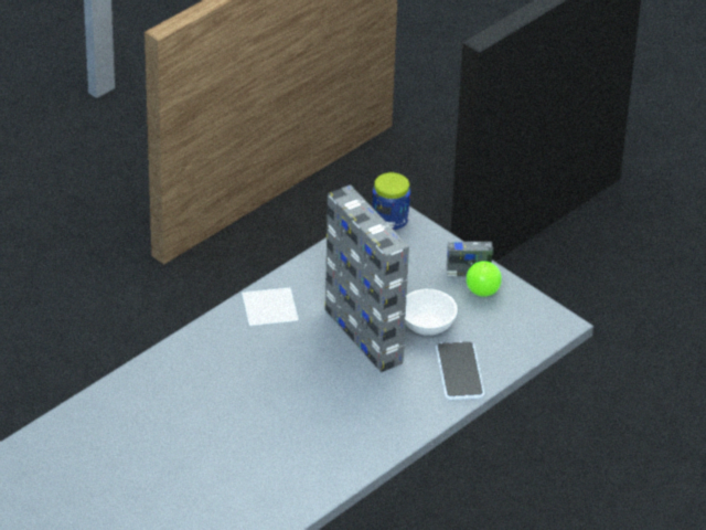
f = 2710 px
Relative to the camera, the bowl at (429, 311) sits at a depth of 546 centimeters.
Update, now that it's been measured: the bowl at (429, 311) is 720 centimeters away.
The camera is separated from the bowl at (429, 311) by 720 centimeters.
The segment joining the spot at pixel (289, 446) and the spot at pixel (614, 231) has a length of 272 centimeters.
